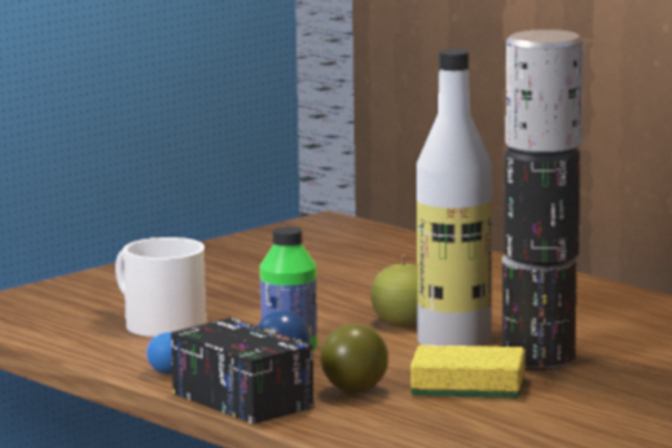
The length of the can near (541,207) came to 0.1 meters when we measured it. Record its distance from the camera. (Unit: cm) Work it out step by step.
Real size = 10.0 cm (from the question)
Edges: (542, 155), (542, 264)
Apparent size = 264 − 155 = 109 px
Focal length ≈ 2900 px
Depth = focal length × real size ÷ apparent size = 2900 × 10.0 ÷ 109 = 266.1 cm
